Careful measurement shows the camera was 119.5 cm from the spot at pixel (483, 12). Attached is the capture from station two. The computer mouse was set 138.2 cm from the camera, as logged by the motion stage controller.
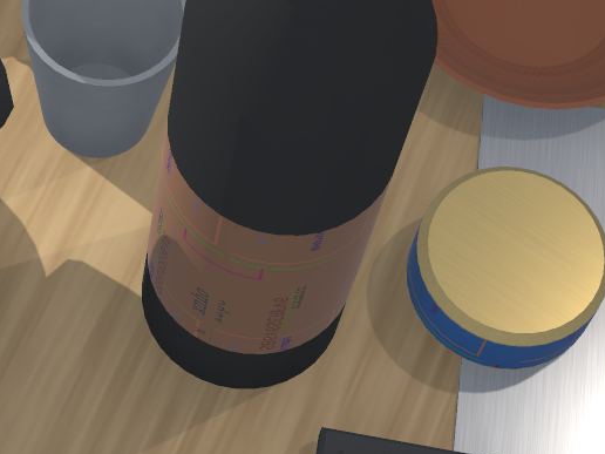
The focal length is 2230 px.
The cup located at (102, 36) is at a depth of 113.6 cm.
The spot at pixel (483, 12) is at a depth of 119.5 cm.
